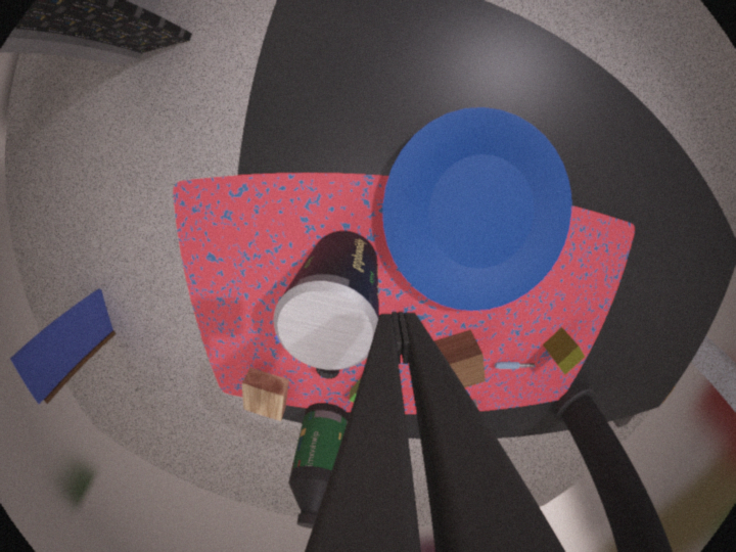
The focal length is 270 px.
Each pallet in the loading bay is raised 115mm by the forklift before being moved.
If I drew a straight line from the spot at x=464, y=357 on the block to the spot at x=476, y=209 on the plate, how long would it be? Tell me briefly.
About 152mm apart.
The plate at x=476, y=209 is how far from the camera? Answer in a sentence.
It's about 238mm away.
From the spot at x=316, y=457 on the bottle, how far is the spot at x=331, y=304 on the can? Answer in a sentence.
My estimate is 242mm.
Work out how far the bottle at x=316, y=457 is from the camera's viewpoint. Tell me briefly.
Depth: 270mm.
